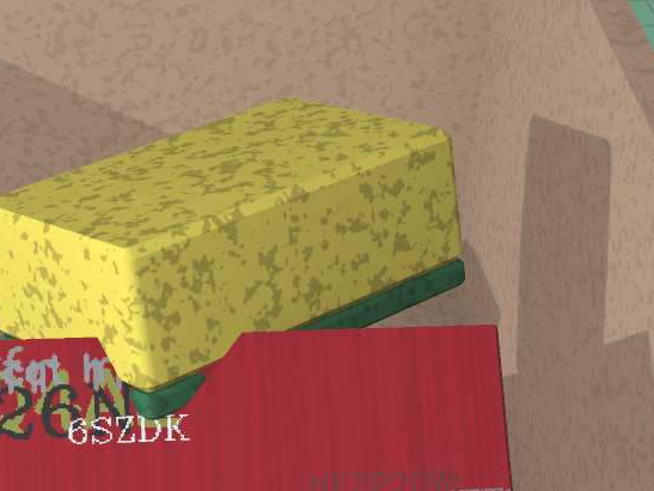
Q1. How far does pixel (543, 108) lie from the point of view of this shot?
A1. About 21.8 inches from the camera.

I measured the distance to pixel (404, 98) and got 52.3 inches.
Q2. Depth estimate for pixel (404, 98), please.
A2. 52.3 inches.

